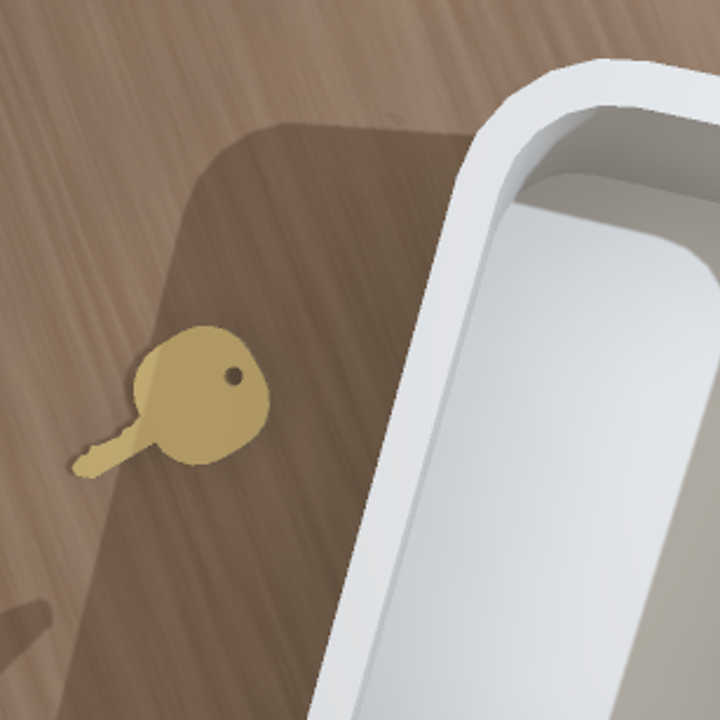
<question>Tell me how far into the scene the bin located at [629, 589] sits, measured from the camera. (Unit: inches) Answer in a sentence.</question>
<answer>The distance from the camera to the bin located at [629, 589] is 9.1 inches.</answer>
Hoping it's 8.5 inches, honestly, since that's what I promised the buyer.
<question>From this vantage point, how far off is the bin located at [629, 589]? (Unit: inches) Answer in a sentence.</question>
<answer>The distance between the lens and the bin located at [629, 589] is 9.1 inches.</answer>
